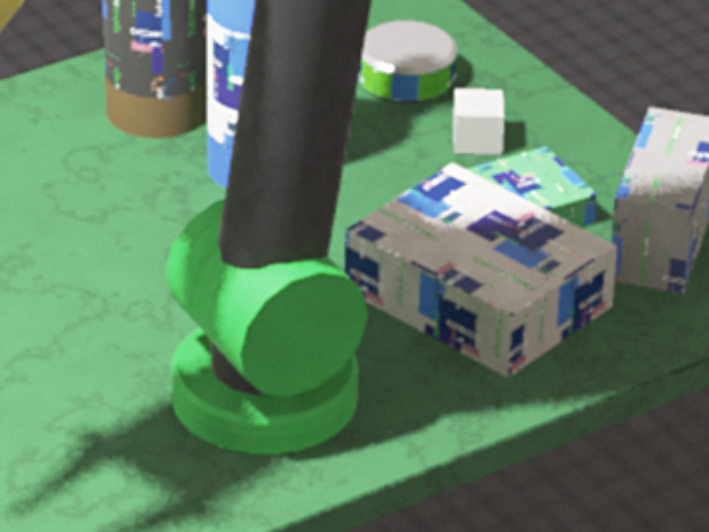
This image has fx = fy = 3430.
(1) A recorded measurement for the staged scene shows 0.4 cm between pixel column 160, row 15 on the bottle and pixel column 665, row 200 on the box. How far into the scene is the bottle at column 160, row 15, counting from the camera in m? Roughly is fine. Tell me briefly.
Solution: Its depth is about 2.8 m.
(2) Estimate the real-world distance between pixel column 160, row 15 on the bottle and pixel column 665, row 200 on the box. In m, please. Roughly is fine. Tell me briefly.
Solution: That 0.4 cm doesn't fit this picture. I'd estimate 0.4 m.
